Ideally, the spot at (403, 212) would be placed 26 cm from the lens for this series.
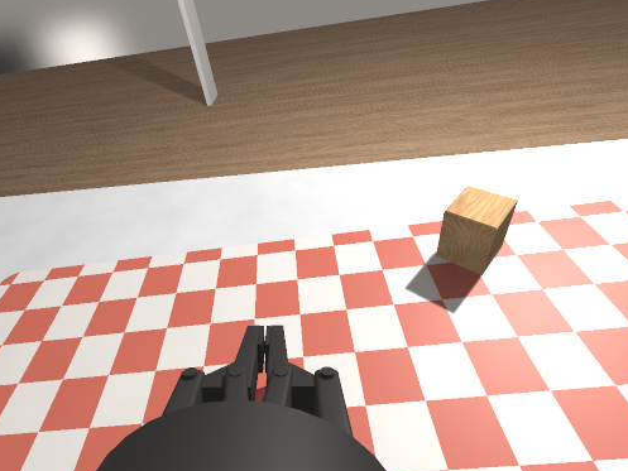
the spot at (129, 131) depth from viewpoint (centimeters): 229
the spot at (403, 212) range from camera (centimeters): 35
